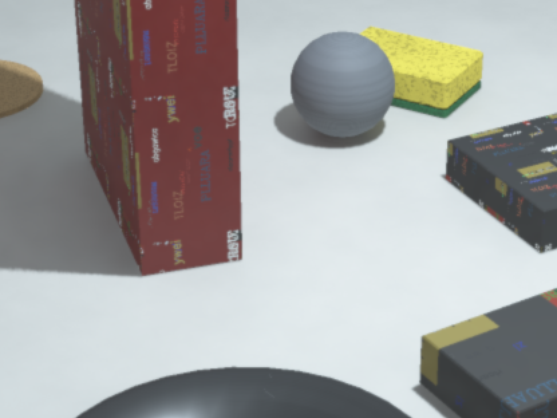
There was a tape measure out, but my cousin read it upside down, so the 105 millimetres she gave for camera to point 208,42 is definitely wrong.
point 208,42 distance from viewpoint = 848 millimetres
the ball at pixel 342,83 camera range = 1008 millimetres
